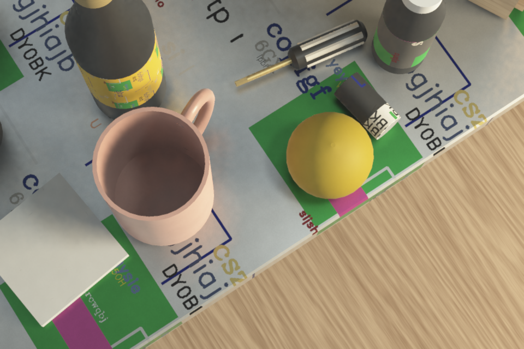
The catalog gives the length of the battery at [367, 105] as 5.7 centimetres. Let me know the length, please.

5.7 centimetres.

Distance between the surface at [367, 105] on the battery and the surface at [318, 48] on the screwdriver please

6.7 centimetres.

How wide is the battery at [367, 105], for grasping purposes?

2.7 centimetres.

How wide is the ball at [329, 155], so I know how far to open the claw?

7.1 centimetres.

